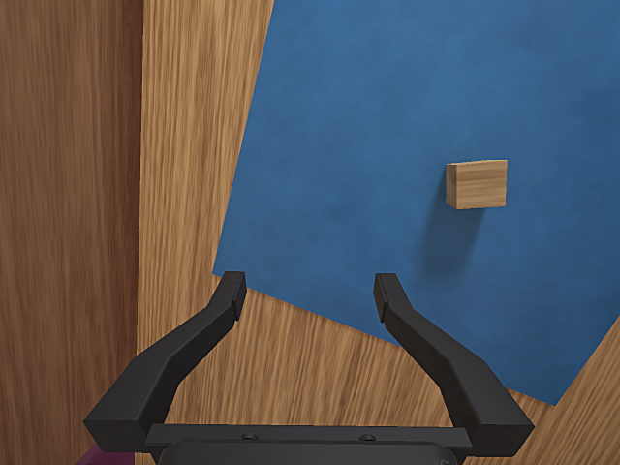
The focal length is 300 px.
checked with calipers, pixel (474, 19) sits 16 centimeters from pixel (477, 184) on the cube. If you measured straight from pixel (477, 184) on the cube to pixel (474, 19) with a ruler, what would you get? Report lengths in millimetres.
160mm

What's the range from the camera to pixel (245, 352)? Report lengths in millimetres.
about 439mm

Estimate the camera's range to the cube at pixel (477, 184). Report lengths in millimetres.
about 285mm

